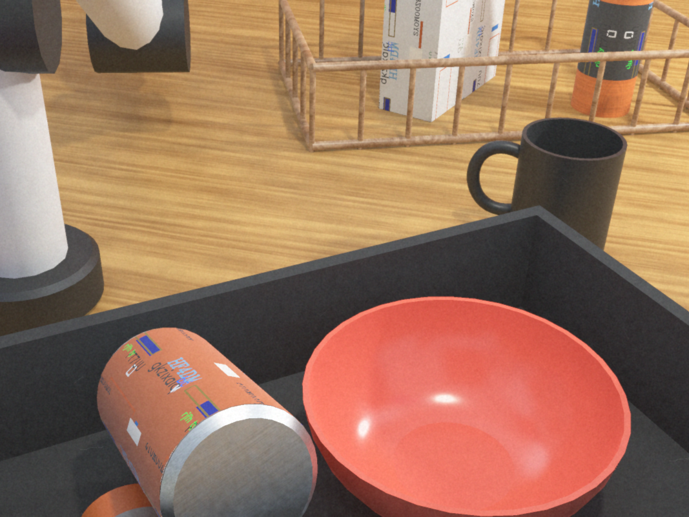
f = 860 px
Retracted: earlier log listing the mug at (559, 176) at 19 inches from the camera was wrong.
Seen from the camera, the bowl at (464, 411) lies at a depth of 19 inches.
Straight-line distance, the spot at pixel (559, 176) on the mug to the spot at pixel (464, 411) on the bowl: 8 inches.
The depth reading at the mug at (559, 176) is 24 inches.
